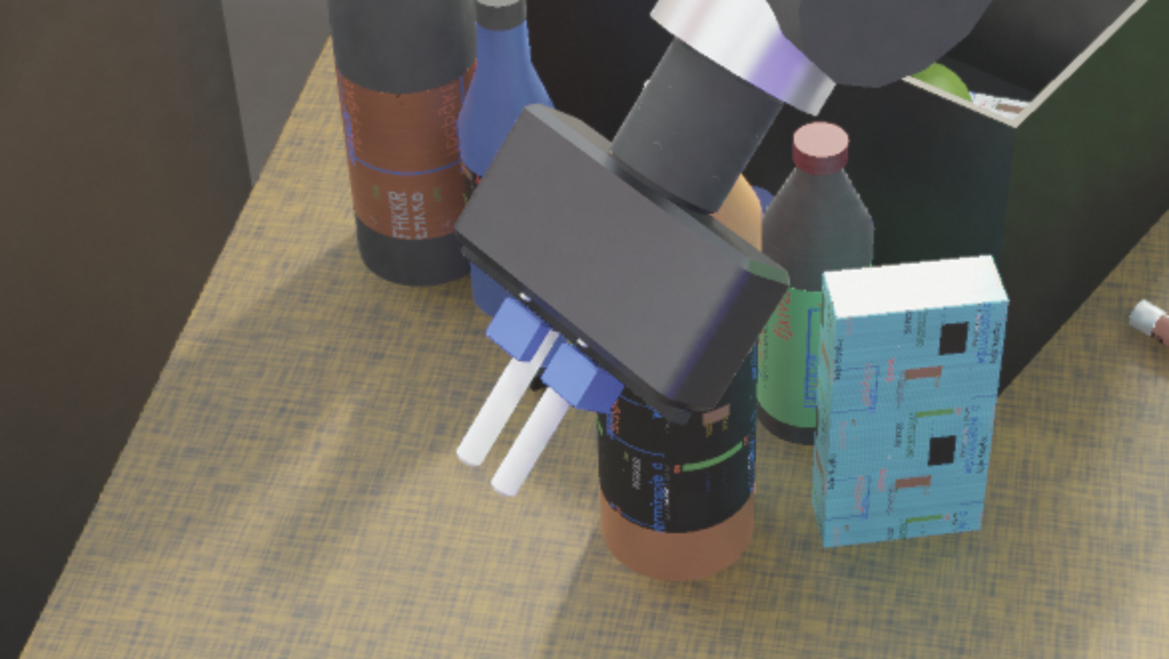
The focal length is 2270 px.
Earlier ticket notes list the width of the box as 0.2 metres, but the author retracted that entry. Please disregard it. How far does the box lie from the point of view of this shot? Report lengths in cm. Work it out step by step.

Real size ≈ 10.0 cm
Endpoints: (816, 396), (994, 405)
Size in pixels = √((994 − 816)² + (405 − 396)²) = 178 px
Distance = focal length × real size / size in pixels = 2270 × 10.0 / 178 = 127.5 cm
